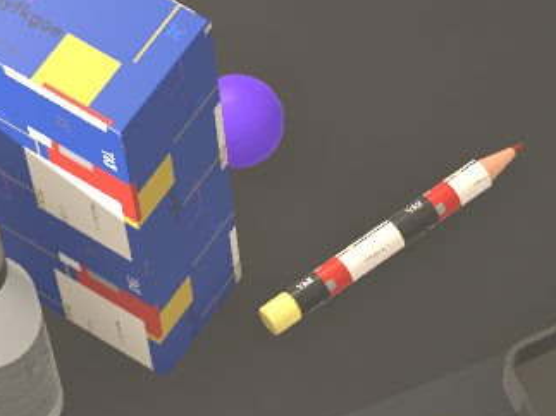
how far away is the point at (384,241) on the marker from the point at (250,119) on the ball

82 mm

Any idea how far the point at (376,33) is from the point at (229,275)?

150 mm

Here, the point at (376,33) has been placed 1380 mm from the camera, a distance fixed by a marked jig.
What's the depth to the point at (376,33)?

1380 mm

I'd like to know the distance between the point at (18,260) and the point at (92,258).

70 mm

